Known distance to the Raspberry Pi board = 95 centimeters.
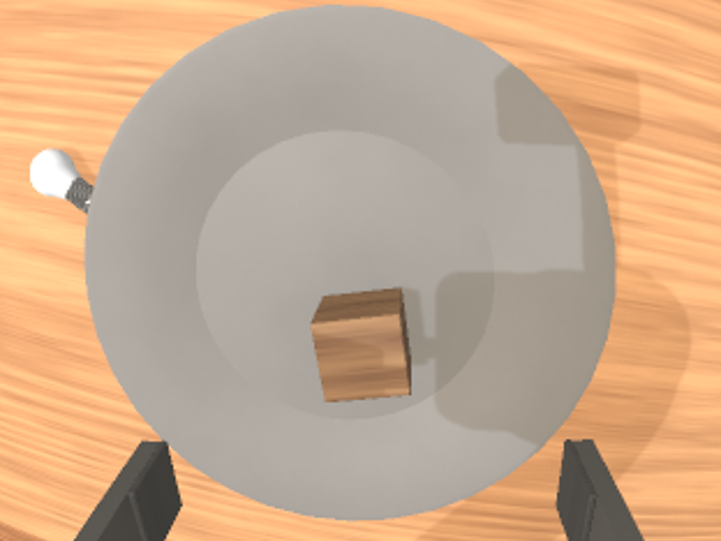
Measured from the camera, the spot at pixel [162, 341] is 25 centimeters away.
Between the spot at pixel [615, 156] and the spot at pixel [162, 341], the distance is 21 centimeters.
